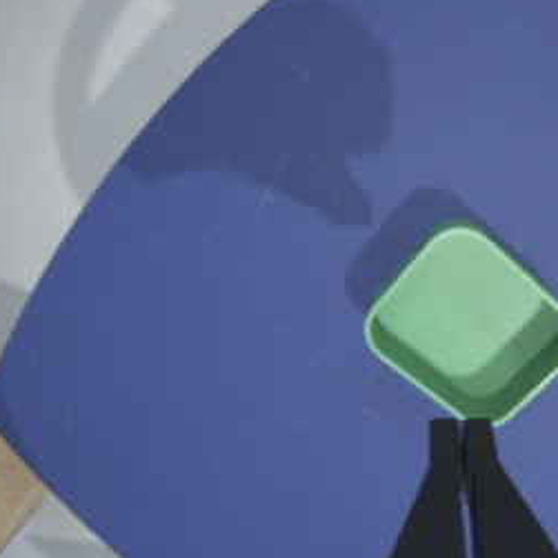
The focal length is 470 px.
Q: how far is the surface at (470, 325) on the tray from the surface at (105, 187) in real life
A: The segment joining the surface at (470, 325) on the tray and the surface at (105, 187) has a length of 24 centimeters.
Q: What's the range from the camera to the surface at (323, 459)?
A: Relative to the camera, the surface at (323, 459) sits at a depth of 29.8 centimeters.
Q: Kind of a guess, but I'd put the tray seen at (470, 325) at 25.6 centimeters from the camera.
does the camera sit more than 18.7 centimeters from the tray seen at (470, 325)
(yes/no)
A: yes
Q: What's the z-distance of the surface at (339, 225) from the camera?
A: The surface at (339, 225) has a depth from the camera of 25.4 centimeters.
